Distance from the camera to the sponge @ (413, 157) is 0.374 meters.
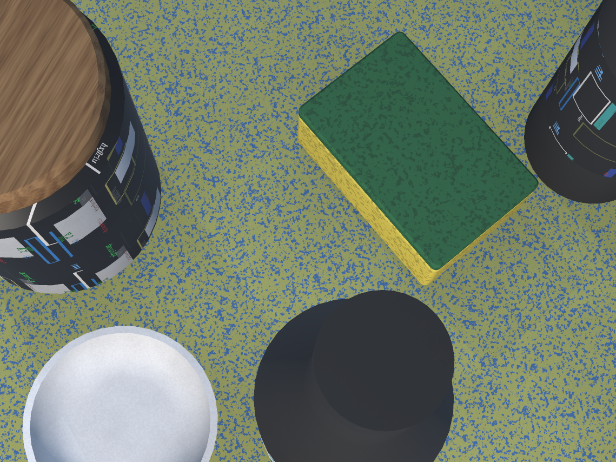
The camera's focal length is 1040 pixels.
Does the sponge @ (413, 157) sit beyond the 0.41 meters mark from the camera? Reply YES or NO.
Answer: NO
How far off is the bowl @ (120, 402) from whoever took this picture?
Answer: That's 0.381 meters.
